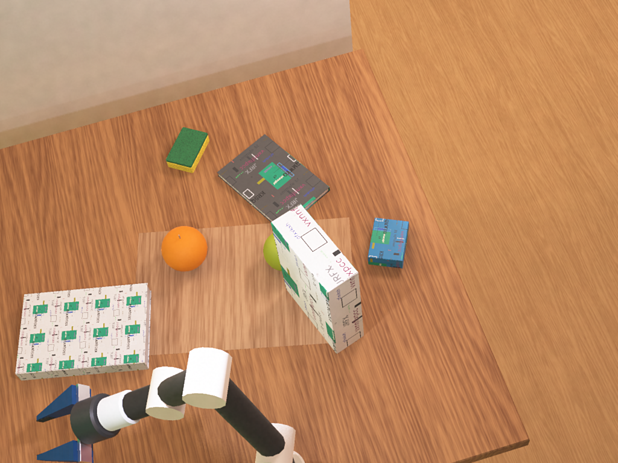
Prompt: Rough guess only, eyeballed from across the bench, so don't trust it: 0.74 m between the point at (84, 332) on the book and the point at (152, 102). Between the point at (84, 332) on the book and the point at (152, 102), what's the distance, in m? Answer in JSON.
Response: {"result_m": 0.67}

